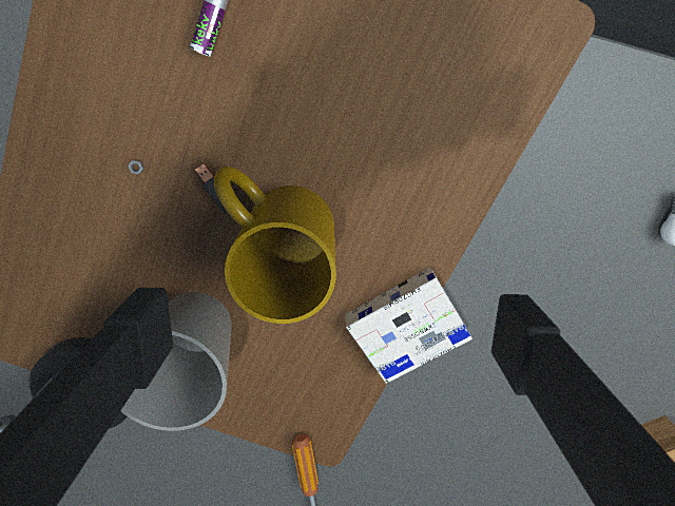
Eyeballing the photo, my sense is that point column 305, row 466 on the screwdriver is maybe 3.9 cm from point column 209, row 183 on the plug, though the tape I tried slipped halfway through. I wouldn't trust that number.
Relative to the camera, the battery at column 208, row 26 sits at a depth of 30.1 cm.
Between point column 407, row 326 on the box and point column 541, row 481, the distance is 25.5 cm.
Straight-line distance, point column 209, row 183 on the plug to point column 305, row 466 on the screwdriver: 28.2 cm.
